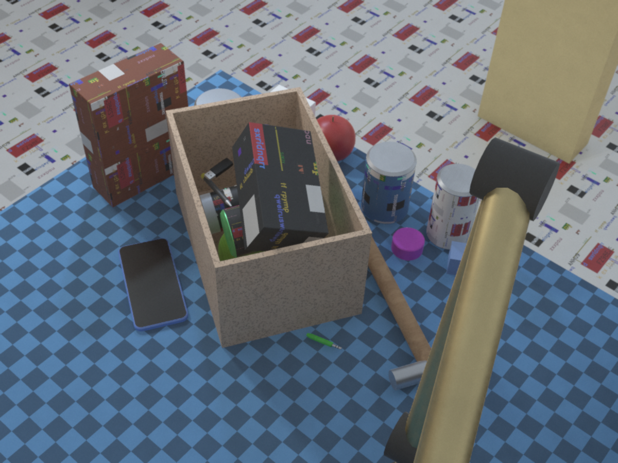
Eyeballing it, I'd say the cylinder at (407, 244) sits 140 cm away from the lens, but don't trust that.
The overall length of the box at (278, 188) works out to 16.1 cm.
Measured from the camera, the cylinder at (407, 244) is 121.4 cm away.
